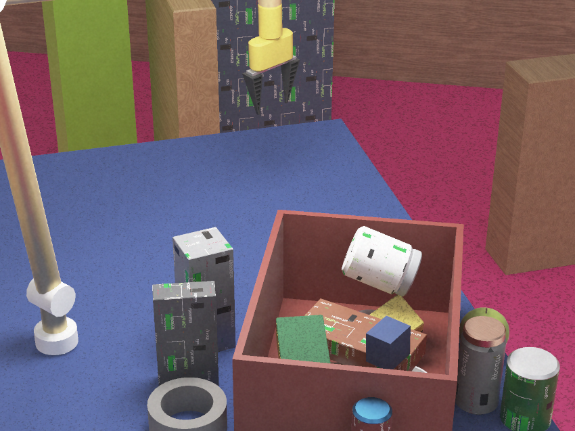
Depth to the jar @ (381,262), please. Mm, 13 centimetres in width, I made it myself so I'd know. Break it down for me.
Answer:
Real size = 13.0 cm, as given
Opposite edges: (348, 248), (415, 275)
Size in the image = sqrt((415 - 348)**2 + (275 - 248)**2) = 72 px
Focal length ~ 1170 px
Depth = focal length * real size / size in the image = 1170 * 13.0 / 72 = 211.2 cm
